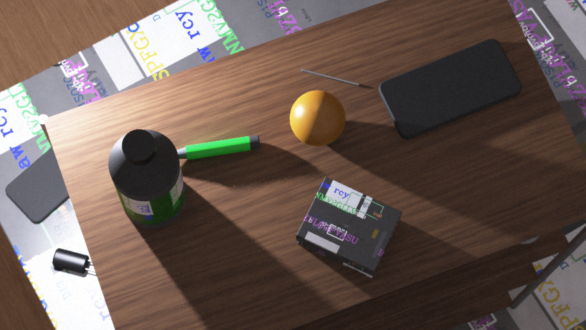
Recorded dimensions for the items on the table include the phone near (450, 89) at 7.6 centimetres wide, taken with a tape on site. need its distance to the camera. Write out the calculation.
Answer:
Actual size = 7.6 cm, as given
Opposite edges: (438, 59), (461, 117)
Size in pixels = √((461 - 438)² + (117 - 59)²) = 62 px
Focal length ≈ 1160 px
Depth = focal length · actual size / size in pixels = 1160 · 7.6 / 62 = 142.2 cm
